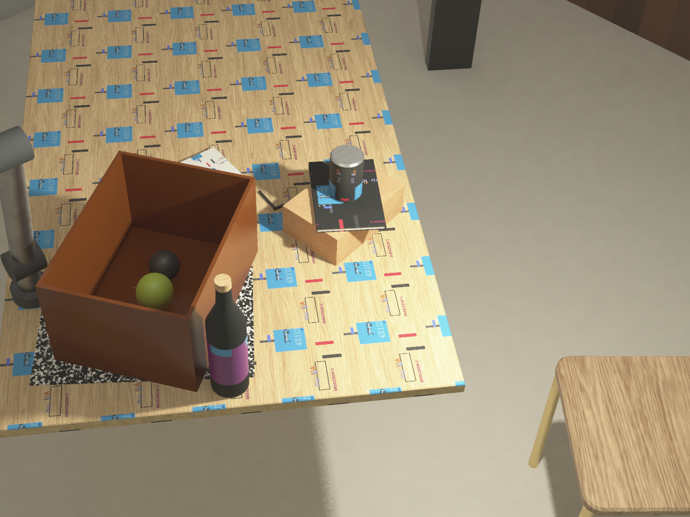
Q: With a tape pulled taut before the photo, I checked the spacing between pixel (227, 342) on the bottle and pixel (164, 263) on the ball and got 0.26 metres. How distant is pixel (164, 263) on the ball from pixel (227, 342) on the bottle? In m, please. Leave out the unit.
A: 0.26
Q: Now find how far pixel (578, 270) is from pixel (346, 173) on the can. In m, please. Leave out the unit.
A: 1.08
